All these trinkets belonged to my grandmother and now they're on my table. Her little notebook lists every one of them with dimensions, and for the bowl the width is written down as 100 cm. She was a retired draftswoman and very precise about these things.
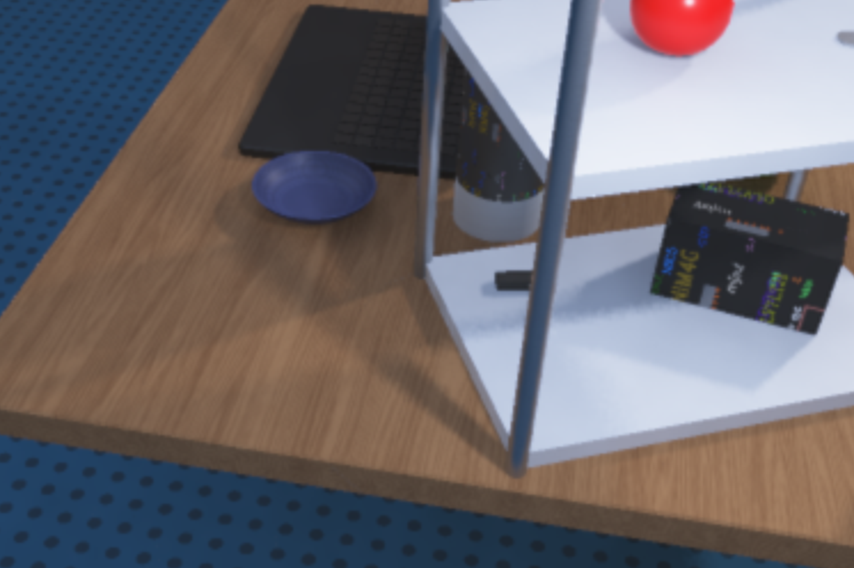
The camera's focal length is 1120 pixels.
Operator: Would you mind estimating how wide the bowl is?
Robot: About 104 mm, going by the photo. Is 100 cm a typo?
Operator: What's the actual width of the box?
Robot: 123 mm
